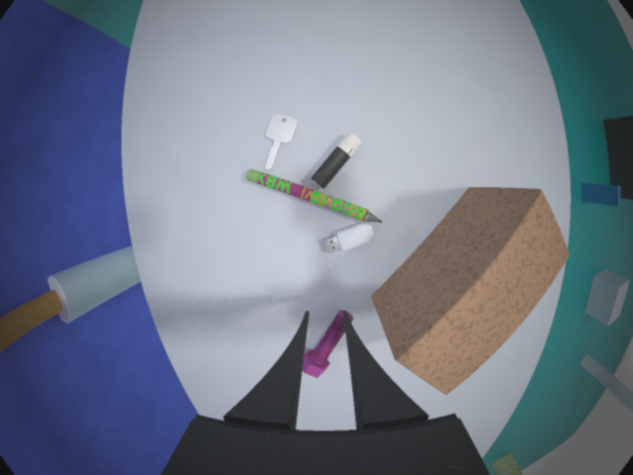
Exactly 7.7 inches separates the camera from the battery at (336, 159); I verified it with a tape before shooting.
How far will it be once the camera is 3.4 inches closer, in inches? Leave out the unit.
4.3

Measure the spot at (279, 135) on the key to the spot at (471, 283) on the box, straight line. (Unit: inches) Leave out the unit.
7.7

